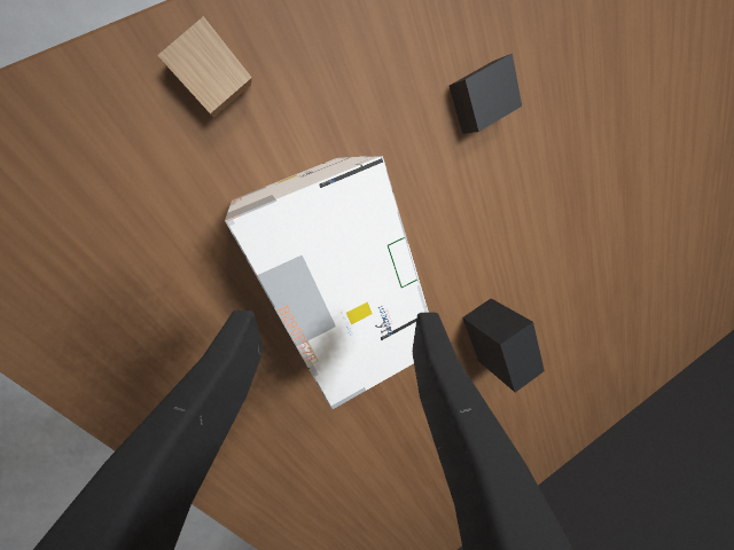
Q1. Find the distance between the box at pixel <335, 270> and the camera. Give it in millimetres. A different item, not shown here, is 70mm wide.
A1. 169mm

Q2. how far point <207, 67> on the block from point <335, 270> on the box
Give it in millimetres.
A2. 137mm

